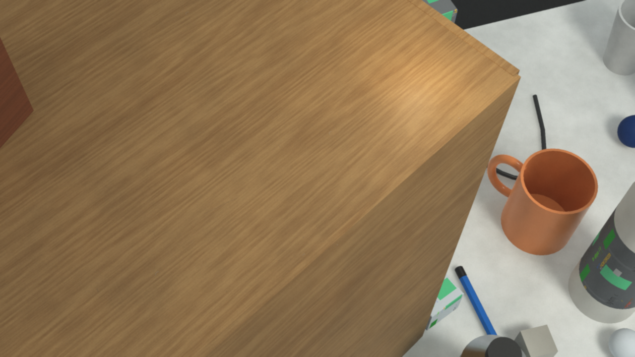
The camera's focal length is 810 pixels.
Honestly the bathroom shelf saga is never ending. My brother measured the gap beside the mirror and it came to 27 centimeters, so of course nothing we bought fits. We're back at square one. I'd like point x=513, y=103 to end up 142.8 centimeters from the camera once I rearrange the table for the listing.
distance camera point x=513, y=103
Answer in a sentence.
The distance from the camera to point x=513, y=103 is 102.2 centimeters.
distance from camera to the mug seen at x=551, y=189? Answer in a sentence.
Seen from the camera, the mug seen at x=551, y=189 lies at a depth of 93.2 centimeters.
